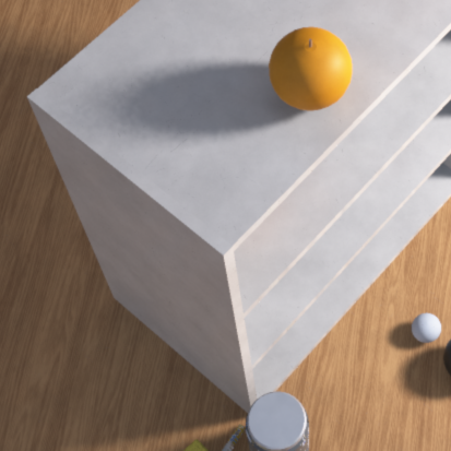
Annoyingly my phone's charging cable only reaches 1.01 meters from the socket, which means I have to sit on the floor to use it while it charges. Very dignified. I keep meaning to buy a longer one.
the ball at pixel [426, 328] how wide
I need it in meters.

0.04 meters

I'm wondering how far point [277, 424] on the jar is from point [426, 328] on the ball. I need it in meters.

0.27 meters

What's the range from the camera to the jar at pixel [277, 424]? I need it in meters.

1.28 meters

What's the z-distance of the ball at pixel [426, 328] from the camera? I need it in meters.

1.44 meters

